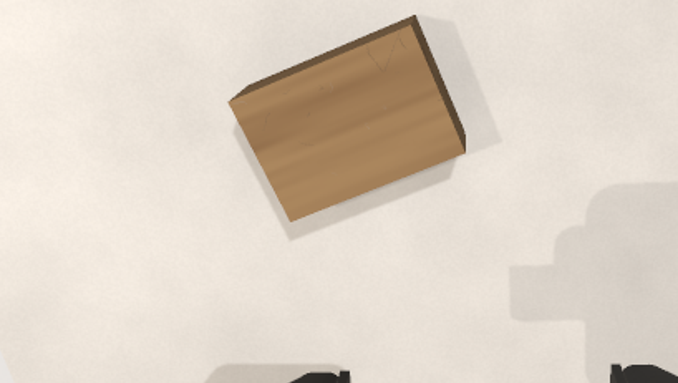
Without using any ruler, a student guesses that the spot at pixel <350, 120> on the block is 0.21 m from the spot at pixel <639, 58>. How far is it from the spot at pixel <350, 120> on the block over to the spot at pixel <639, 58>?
Taking depth into account, the spot at pixel <350, 120> on the block and the spot at pixel <639, 58> are 0.07 m apart.
